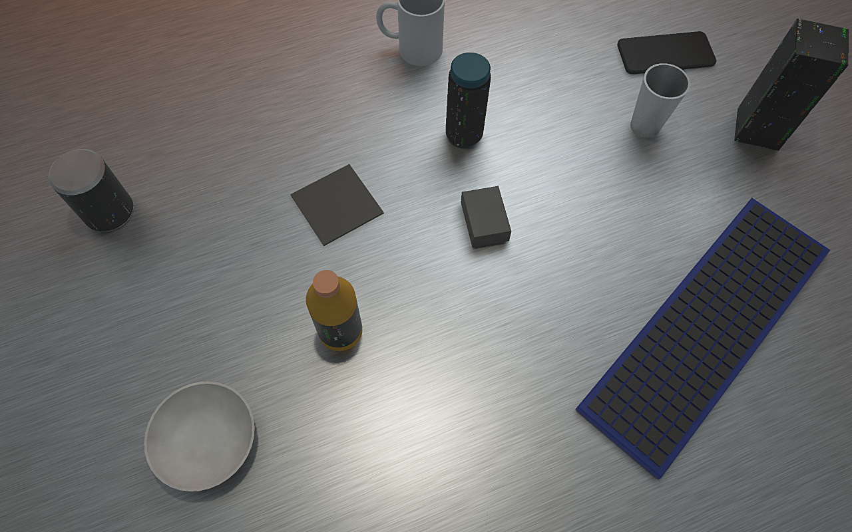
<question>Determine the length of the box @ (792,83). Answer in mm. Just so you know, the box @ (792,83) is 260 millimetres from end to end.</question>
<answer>260 millimetres</answer>
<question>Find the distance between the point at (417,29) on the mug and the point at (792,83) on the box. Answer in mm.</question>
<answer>about 721 millimetres</answer>
